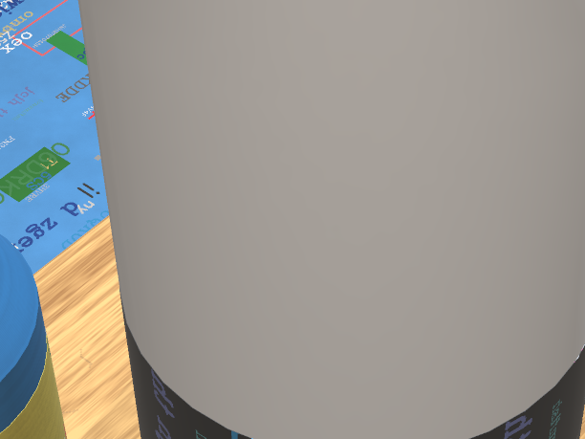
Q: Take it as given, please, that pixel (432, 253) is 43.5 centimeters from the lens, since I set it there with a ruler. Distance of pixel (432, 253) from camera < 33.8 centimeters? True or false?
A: False
